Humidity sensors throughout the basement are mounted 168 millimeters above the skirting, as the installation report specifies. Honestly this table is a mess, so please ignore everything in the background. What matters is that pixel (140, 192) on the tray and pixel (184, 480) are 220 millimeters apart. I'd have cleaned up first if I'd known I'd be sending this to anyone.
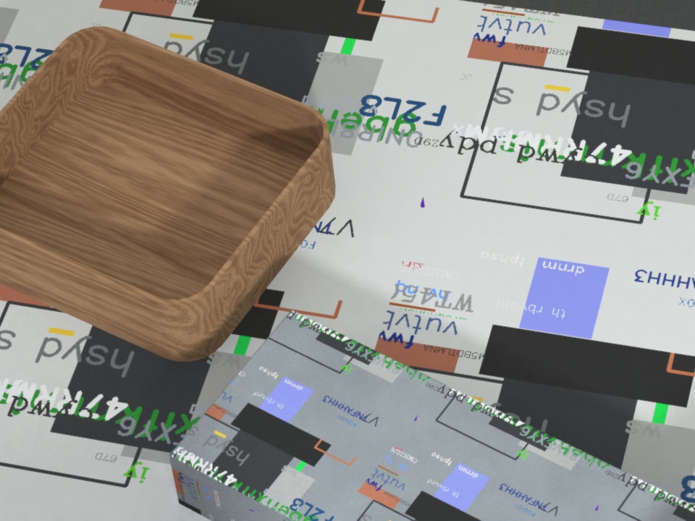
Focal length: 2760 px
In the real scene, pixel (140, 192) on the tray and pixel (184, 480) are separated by 220 millimeters, point to point.
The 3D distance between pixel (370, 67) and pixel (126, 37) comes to 145 millimeters.
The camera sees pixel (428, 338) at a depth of 1480 millimeters.
